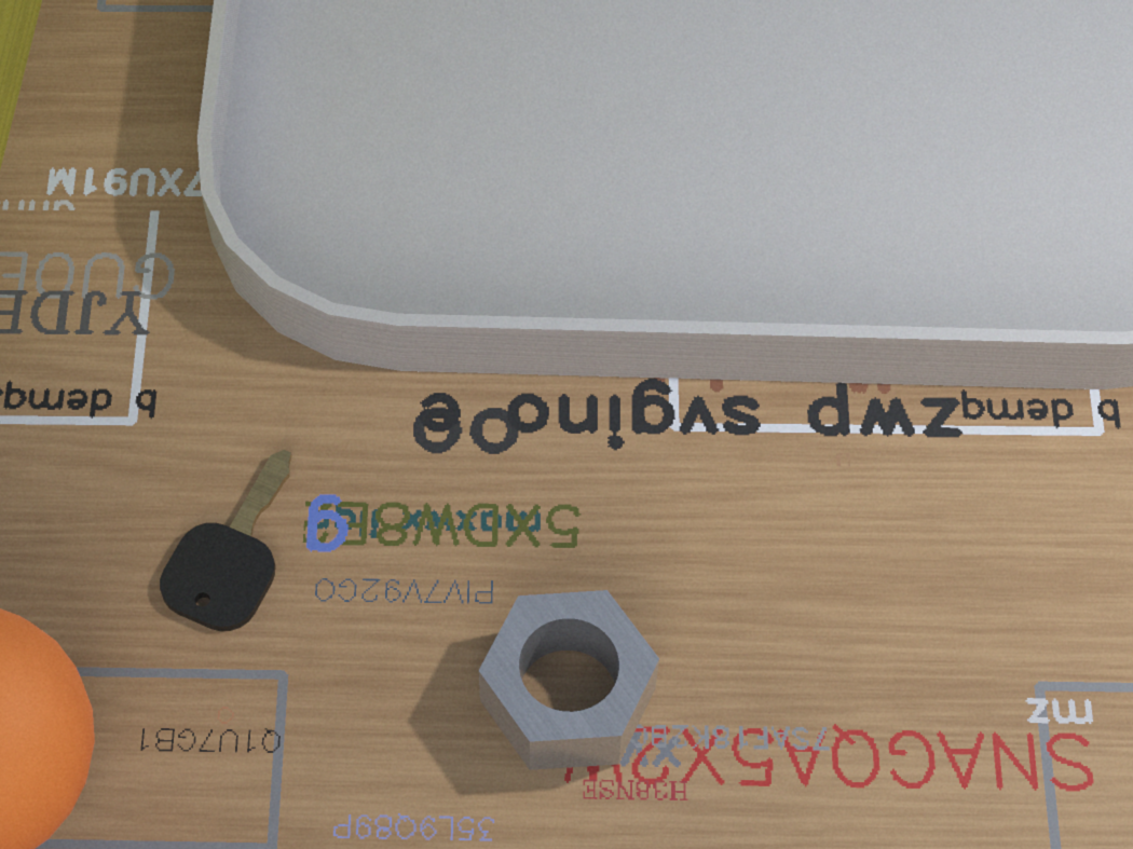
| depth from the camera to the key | 59.1 centimetres |
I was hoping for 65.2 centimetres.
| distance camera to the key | 59.1 centimetres |
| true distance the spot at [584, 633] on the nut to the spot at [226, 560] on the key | 9.6 centimetres |
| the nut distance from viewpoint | 56.8 centimetres |
